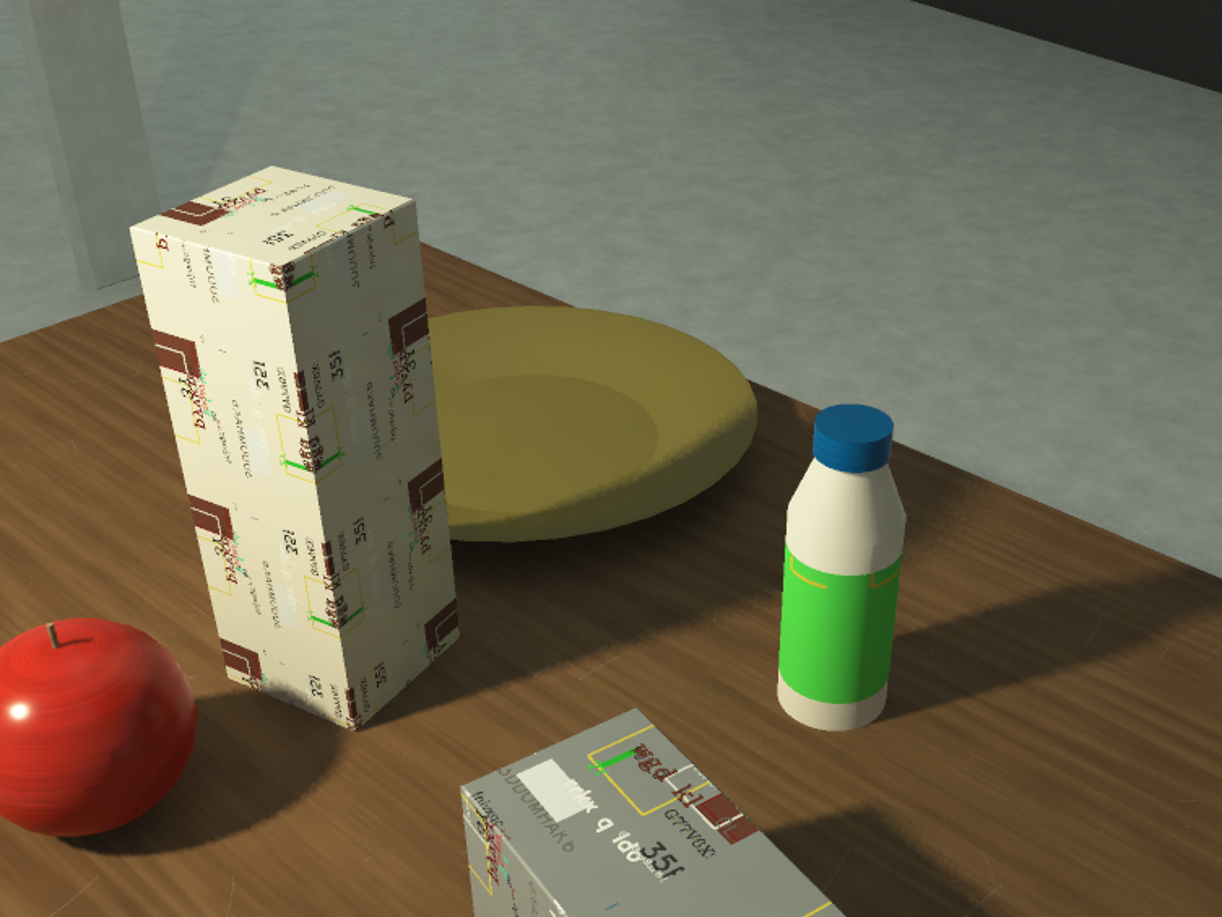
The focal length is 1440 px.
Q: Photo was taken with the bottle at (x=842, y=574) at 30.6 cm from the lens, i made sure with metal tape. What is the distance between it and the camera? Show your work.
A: Depth = 30.6 cm (given)
No estimate is needed, so the answer is 30.6 cm.
